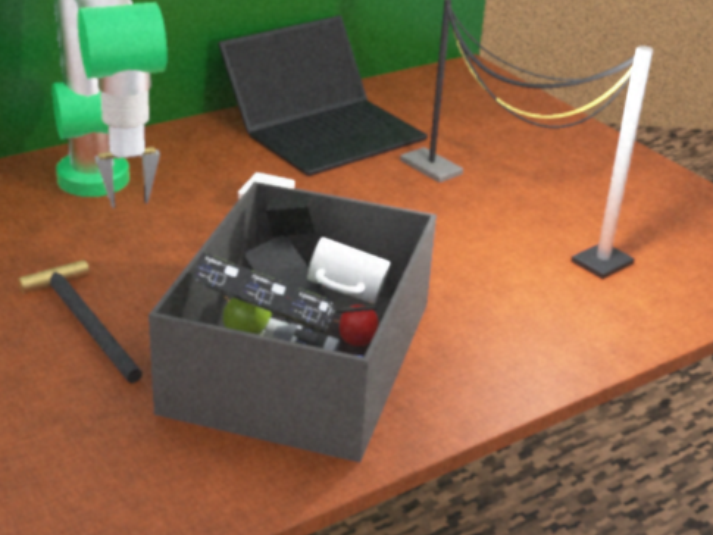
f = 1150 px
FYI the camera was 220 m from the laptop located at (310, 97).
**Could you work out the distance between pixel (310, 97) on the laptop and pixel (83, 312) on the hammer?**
roughly 0.86 m

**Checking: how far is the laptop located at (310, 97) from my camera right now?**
Roughly 2.43 m. The 220 m figure must have the wrong number or unit.

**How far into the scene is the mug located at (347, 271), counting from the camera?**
That's 1.69 m.

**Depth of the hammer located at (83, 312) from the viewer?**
1.76 m.

